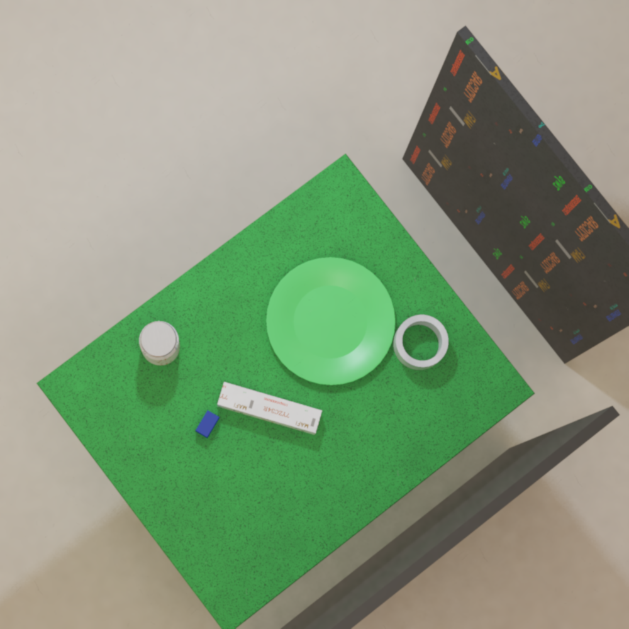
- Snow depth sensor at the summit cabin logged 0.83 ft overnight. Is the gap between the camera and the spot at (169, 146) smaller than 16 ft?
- yes
